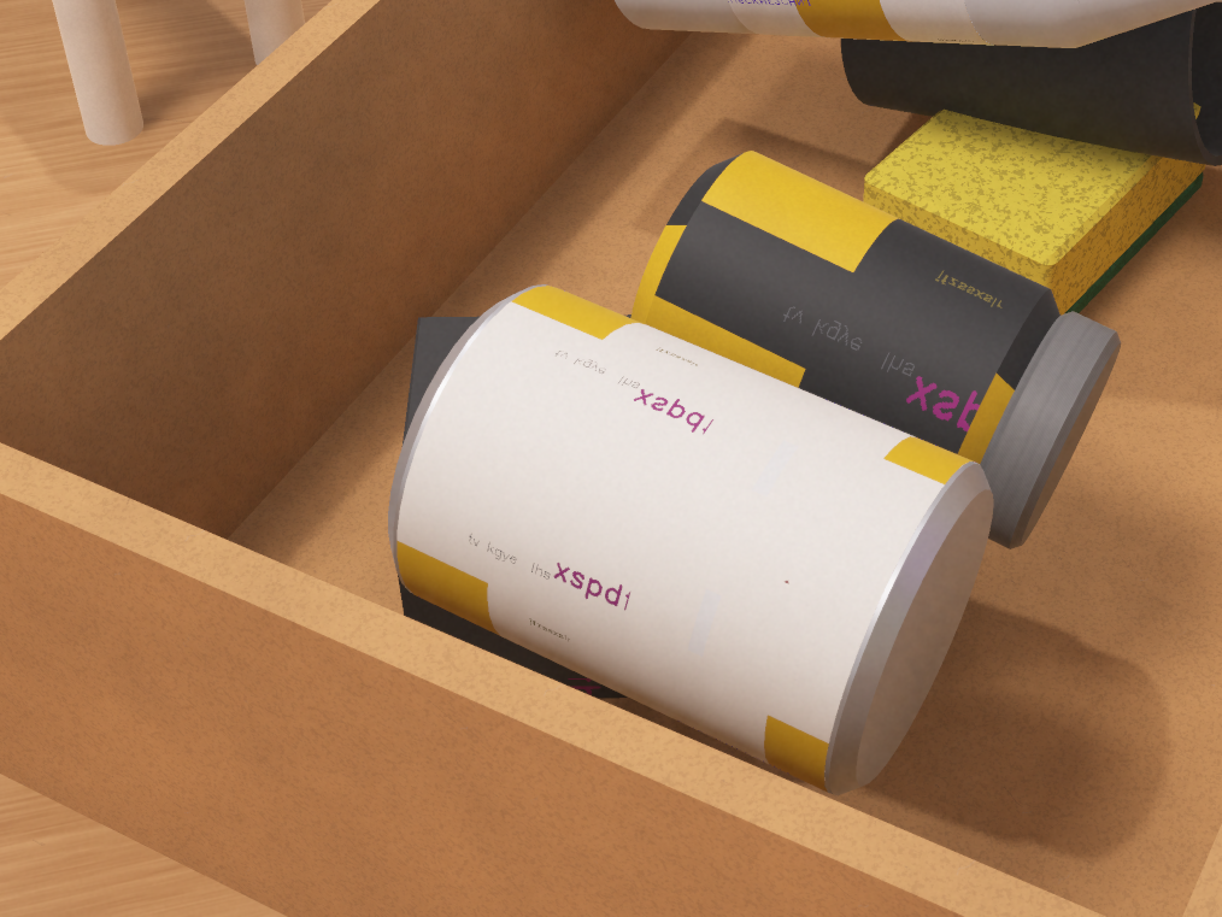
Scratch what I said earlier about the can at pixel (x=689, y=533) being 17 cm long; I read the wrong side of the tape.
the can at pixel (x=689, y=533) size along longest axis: 12.5 cm
